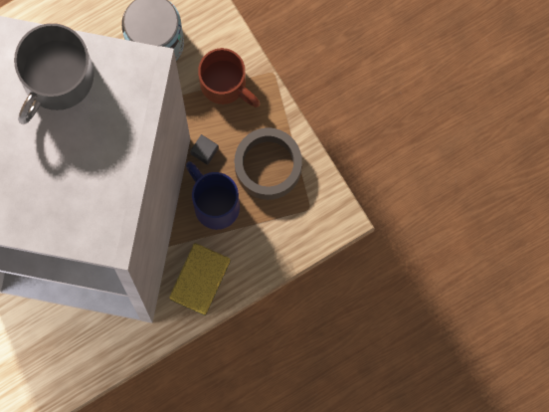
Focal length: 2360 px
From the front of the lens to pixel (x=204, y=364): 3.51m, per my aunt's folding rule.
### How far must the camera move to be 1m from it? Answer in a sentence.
That would be 2.51m.

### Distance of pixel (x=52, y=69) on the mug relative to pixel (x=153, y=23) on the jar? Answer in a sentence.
It comes to 0.43m.

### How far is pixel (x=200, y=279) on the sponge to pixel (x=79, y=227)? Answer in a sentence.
I get 0.5m.

